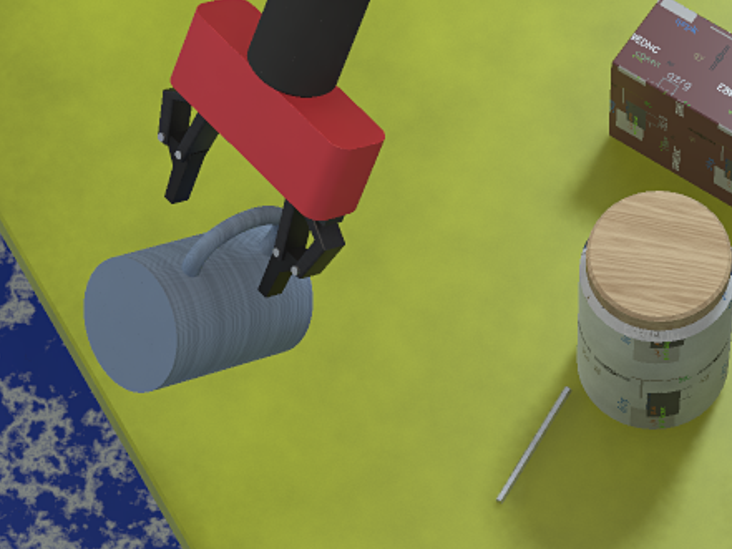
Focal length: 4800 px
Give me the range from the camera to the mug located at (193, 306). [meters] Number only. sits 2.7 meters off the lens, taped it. 2.7
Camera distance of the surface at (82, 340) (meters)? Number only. 2.9
